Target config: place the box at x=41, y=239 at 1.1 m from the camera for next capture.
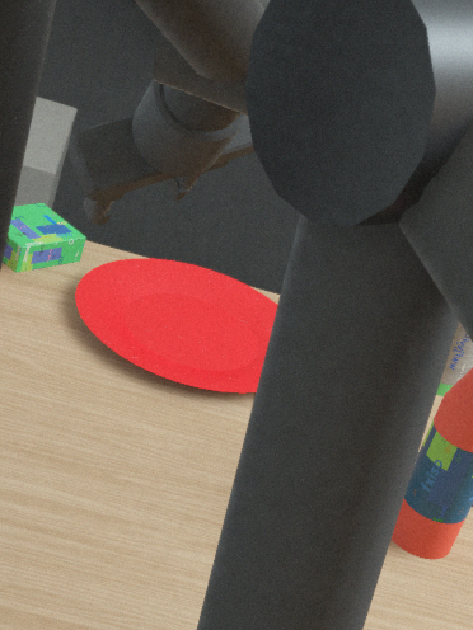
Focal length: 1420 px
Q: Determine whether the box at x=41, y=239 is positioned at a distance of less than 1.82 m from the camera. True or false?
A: true
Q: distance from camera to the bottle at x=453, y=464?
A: 1.16 m
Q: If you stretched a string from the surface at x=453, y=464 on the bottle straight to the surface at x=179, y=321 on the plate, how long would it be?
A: 0.37 m
